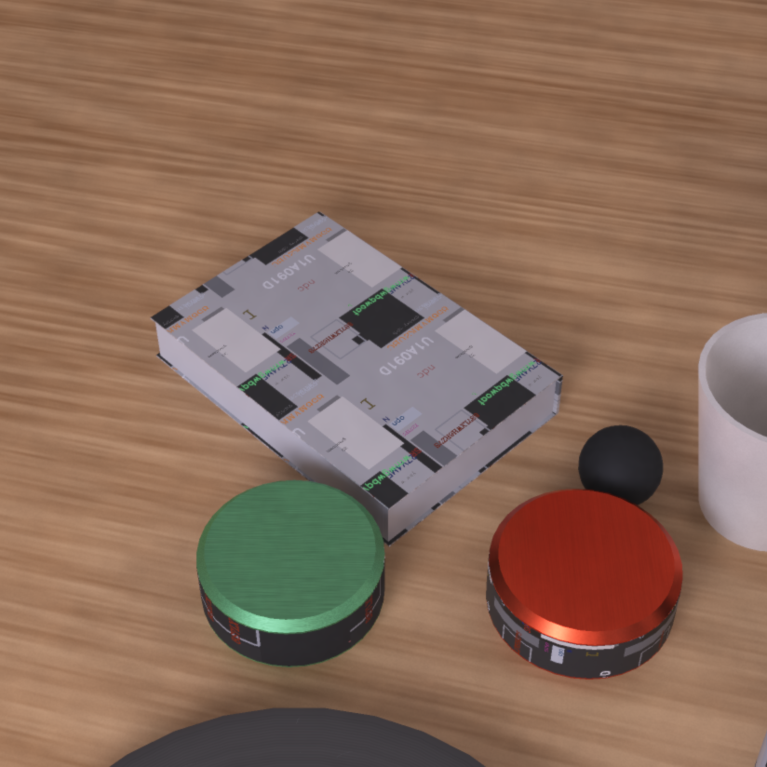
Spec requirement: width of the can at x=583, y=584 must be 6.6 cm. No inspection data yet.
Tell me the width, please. 8.3 cm
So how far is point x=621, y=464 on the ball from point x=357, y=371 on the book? 14 cm
